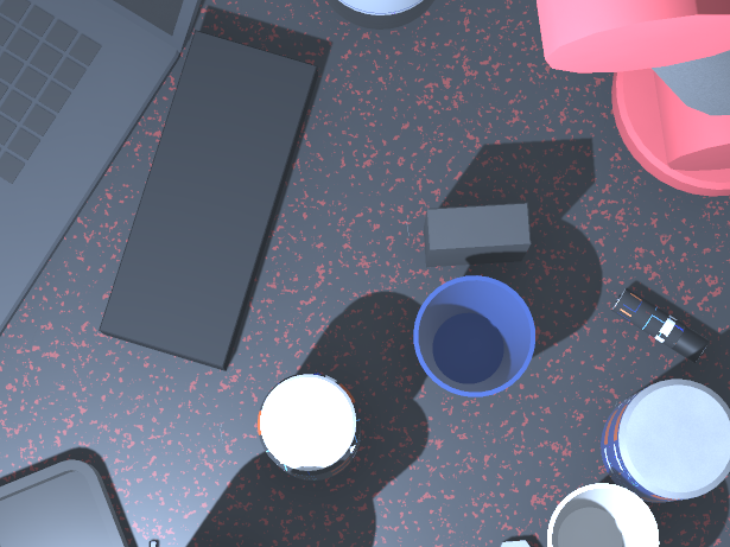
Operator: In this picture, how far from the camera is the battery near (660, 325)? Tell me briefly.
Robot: Somewhere near 4.7 feet.
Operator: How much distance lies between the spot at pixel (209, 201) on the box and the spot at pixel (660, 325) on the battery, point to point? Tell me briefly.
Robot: Approximately 1 foot.
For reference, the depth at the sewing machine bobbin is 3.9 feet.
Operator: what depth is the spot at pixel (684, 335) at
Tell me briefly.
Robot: Somewhere near 4.6 feet.
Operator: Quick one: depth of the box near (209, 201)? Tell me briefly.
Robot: The camera is 4.6 feet from the box near (209, 201).
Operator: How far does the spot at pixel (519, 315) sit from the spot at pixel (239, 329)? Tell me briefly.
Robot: roughly 0.6 feet
